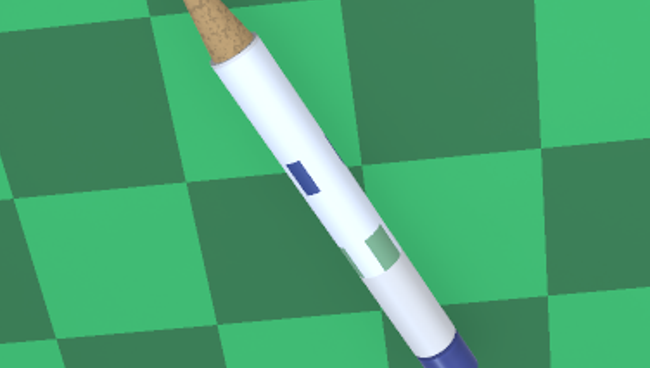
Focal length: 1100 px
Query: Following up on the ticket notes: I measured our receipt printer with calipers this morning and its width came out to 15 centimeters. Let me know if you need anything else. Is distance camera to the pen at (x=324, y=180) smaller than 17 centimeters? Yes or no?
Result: No.
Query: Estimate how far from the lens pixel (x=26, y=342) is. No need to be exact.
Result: 24 centimeters.
